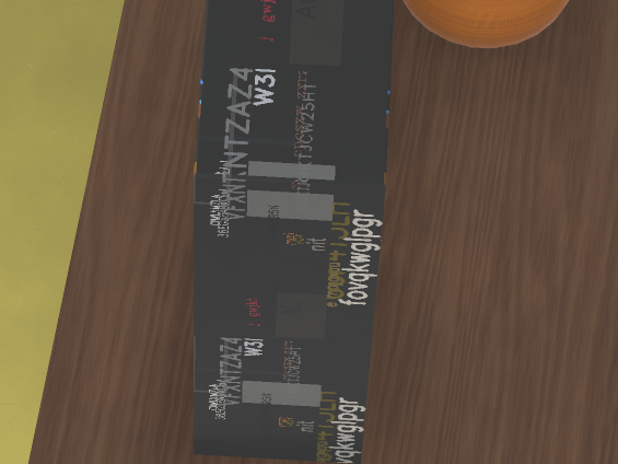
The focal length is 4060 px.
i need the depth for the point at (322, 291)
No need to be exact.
1.4 m
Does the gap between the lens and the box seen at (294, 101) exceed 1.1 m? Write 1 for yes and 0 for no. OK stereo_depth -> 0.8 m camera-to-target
0
